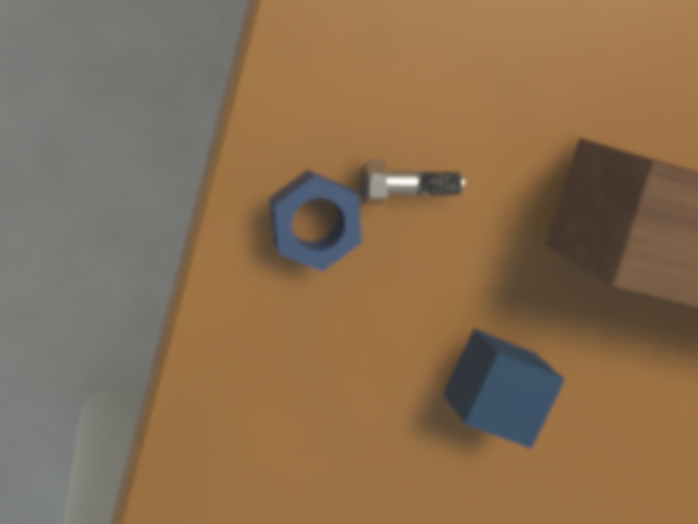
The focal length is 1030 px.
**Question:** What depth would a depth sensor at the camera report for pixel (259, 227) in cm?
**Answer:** 40.1

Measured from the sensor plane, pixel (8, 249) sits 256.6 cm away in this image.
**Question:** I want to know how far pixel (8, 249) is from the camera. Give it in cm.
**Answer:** 256.6

